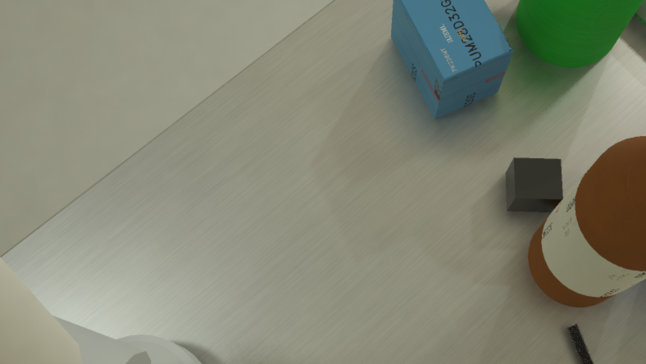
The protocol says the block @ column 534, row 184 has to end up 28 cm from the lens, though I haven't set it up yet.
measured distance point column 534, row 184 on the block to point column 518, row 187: 1 cm
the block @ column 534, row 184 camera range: 46.4 cm
